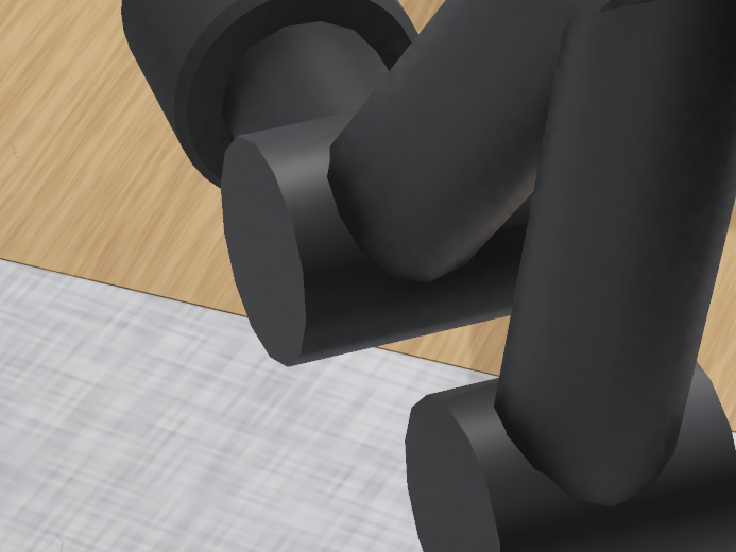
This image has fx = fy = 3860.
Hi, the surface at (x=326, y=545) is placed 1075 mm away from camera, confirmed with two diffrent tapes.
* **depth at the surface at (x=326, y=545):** 1075 mm
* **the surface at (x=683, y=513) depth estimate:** 935 mm
